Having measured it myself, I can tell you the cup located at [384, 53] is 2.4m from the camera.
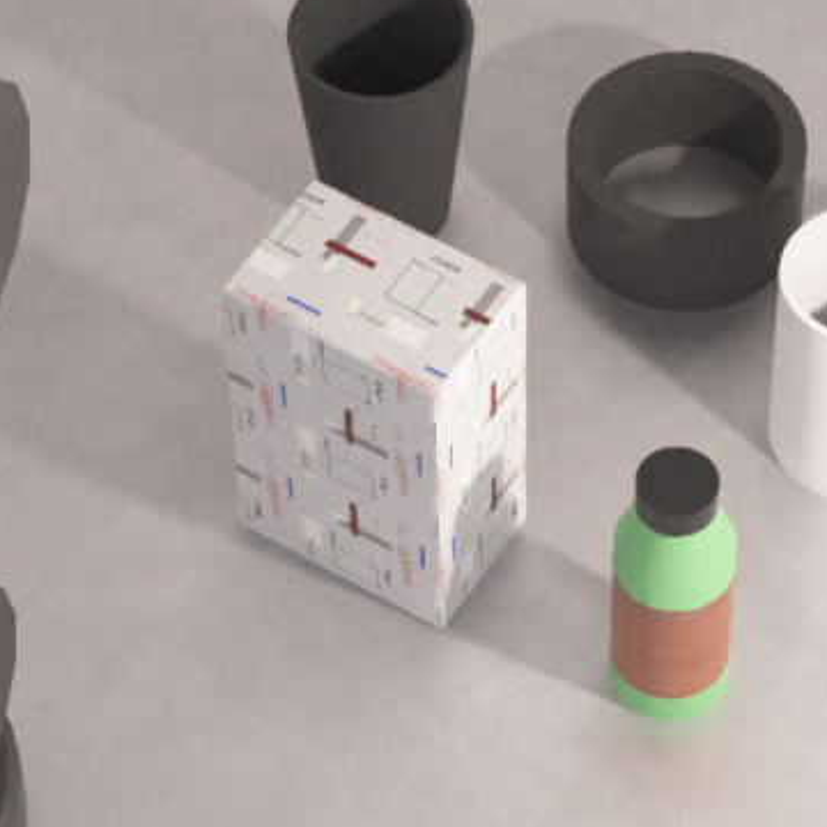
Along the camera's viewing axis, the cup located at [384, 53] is 2.4m out.
